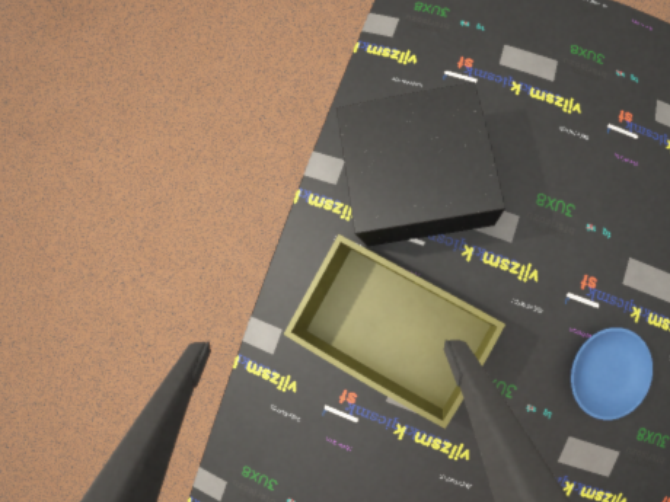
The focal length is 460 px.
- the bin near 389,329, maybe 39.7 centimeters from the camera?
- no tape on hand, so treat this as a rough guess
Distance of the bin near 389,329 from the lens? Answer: 47.5 centimeters
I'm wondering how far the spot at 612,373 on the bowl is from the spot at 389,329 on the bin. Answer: 25.1 centimeters
